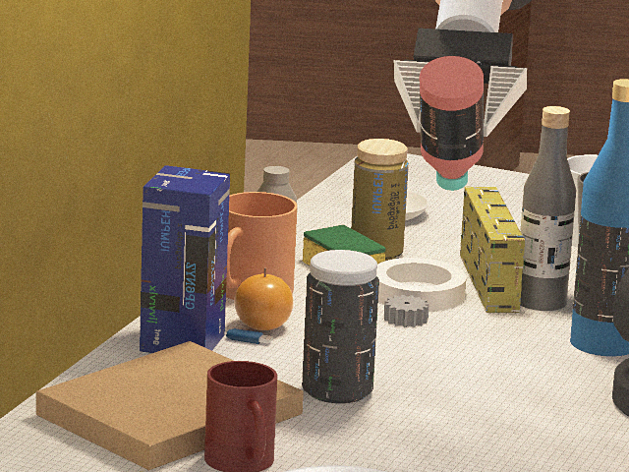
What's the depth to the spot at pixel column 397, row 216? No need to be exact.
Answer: Somewhere near 10 ft.
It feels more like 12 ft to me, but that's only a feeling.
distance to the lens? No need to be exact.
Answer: 10 ft, roughly.
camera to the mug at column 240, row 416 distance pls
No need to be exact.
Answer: Approximately 8 ft.
